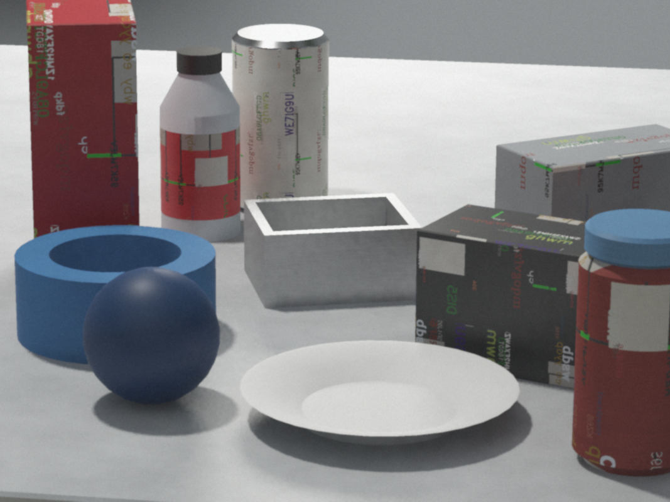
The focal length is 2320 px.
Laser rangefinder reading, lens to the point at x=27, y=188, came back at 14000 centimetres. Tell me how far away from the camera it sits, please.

14000 centimetres can't be right. It looks like about 165.2 centimetres.

